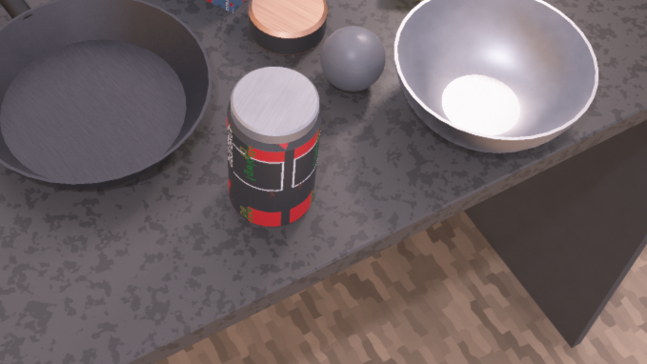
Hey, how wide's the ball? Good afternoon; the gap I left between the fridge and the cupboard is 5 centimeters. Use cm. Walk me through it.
Depth ≈ 95.7 cm
Edges: (330, 81), (375, 35)
Size in pixels = √((375 - 330)² + (81 - 35)²) = 64 px
Focal length ≈ 950 px
Physical size = depth · size in pixels / focal length = 95.7 · 64 / 950 = 6.4 cm
